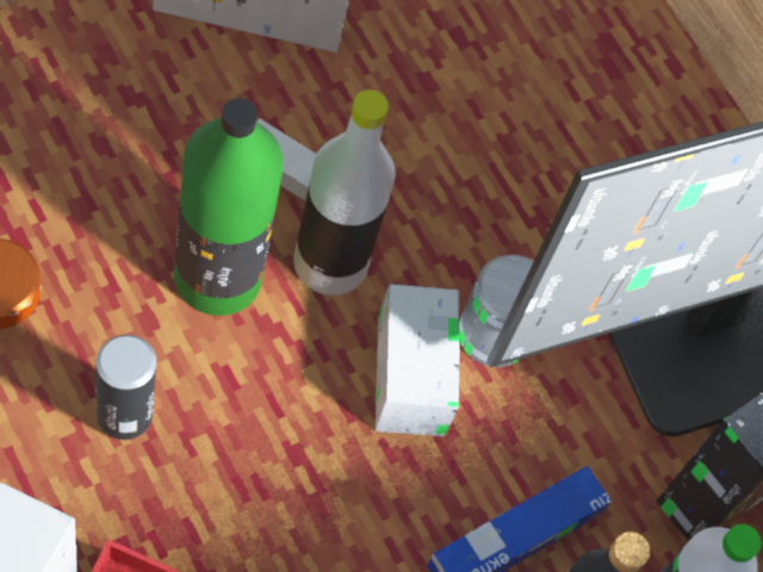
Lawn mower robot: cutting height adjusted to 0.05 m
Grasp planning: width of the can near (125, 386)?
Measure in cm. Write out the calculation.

Distance ≈ 161.0 cm
Opposite edges: (97, 387), (154, 387)
Size in the image = 154 - 97 = 57 px
Focal length ≈ 1800 px
Physical size = distance × size in the image / focal length = 161.0 × 57 / 1800 = 5.1 cm
